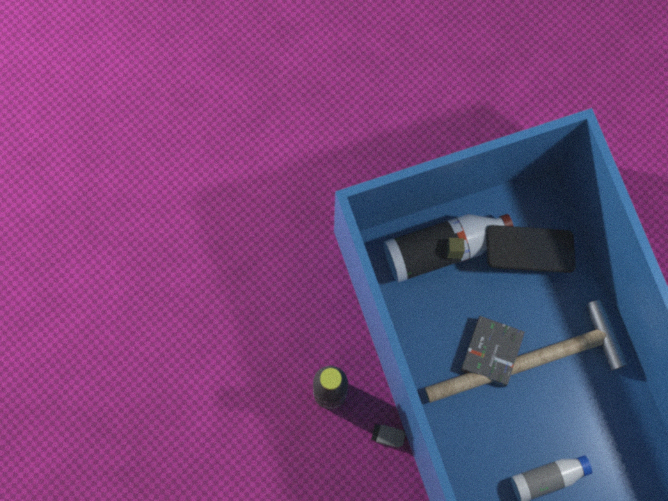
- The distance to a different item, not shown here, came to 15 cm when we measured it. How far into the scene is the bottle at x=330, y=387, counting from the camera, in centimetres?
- 167cm
